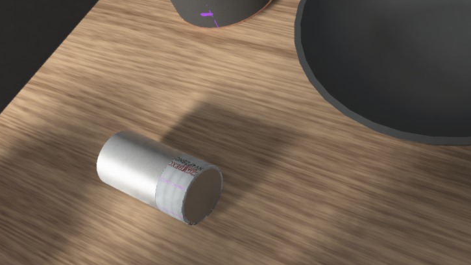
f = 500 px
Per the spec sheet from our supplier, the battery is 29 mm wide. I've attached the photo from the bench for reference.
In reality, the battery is 29 mm wide.
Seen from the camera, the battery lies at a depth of 240 mm.
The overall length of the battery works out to 65 mm.
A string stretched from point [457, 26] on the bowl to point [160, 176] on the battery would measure 179 mm.
